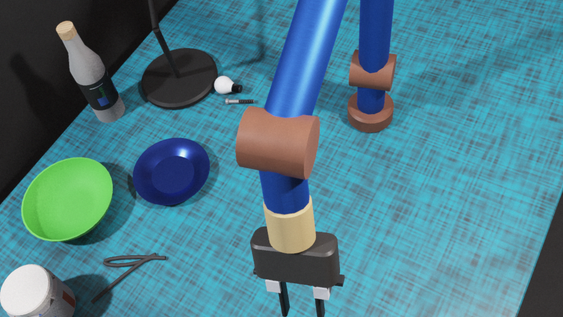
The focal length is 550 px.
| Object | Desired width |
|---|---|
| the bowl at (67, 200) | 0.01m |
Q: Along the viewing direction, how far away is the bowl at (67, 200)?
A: ~1.011m
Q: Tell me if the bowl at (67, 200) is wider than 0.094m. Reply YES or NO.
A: YES
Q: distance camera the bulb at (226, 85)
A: ~1.063m
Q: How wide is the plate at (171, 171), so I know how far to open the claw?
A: ~0.142m
